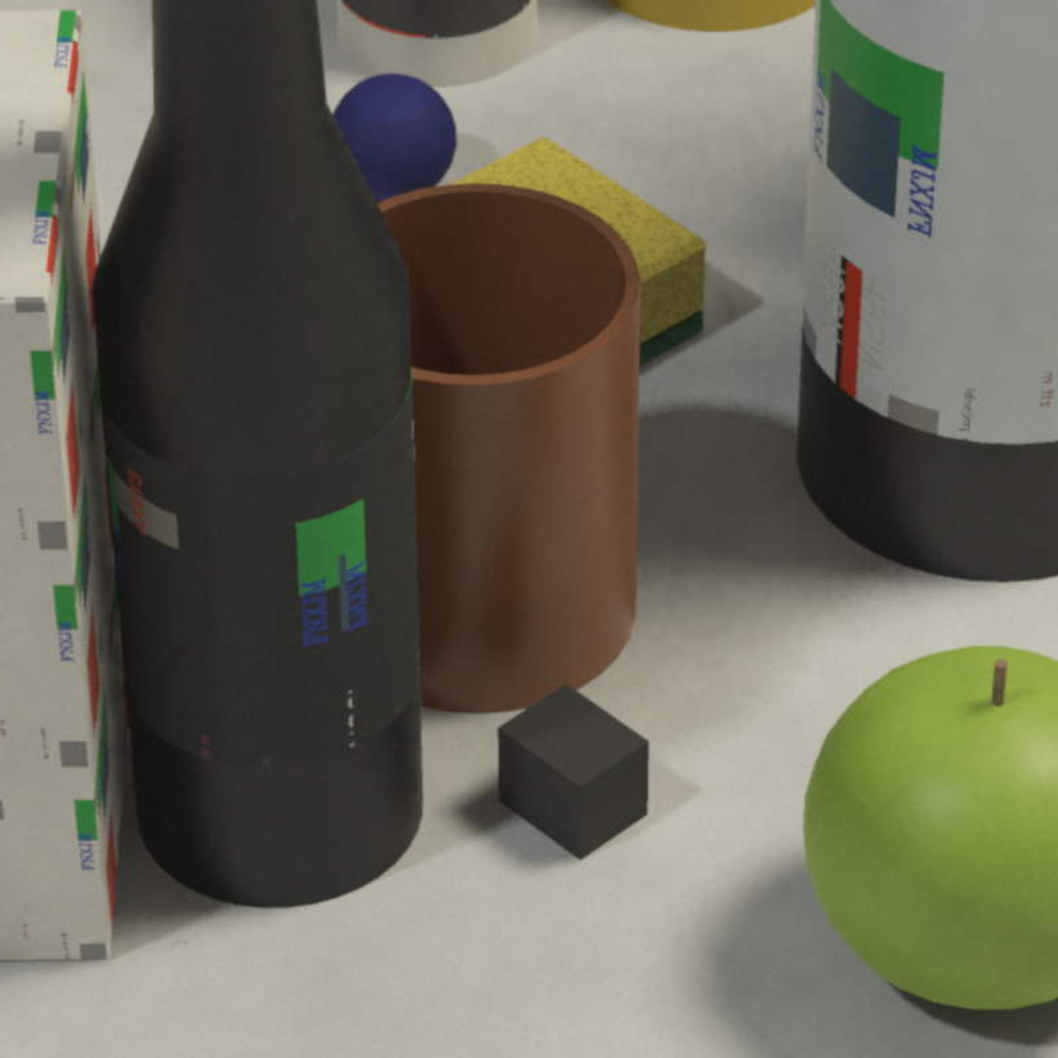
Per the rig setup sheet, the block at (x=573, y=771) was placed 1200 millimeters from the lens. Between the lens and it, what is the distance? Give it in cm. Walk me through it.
Depth: about 120.0 cm (your figure)
There's nothing to calculate: the depth is 120.0 cm.
